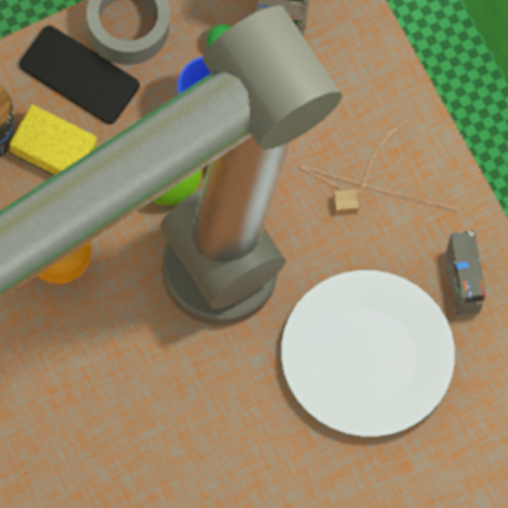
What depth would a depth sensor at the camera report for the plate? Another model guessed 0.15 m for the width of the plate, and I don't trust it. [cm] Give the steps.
True size ≈ 21.2 cm
Endpoints: (307, 292), (428, 413)
Size in pixels = sqrt((428 - 307)^2 + (413 - 292)^2) = 171 px
Focal length ≈ 4350 px
Depth = focal length * true size / size in pixels = 4350 * 21.2 / 171 = 539.3 cm
